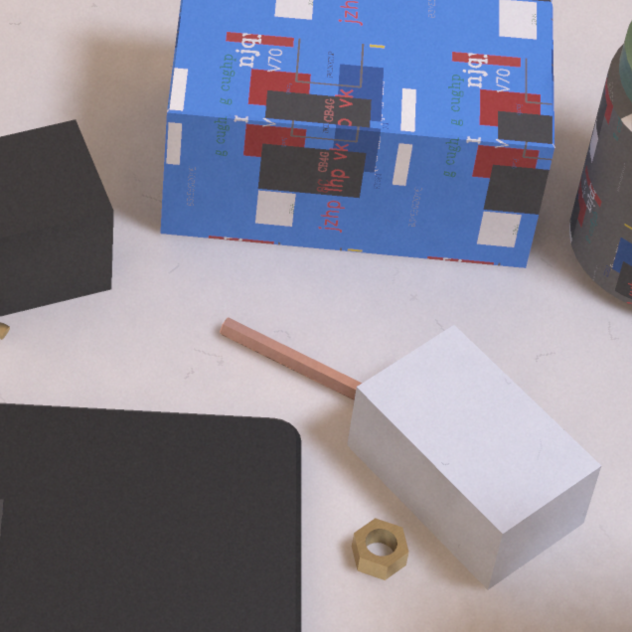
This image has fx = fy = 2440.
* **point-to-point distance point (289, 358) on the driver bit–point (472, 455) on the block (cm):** 8.3
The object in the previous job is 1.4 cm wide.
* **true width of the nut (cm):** 1.8
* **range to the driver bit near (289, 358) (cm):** 82.9
